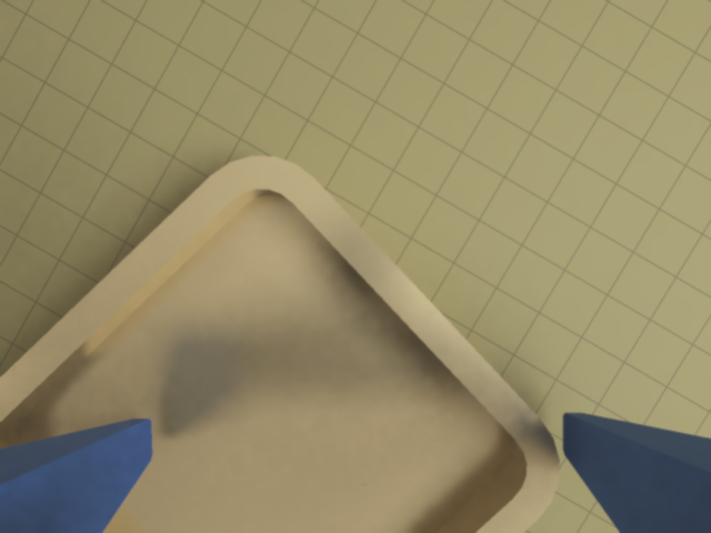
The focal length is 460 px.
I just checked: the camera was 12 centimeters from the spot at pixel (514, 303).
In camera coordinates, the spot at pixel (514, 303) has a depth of 12 centimeters.
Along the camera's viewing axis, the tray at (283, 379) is 11.8 centimeters out.
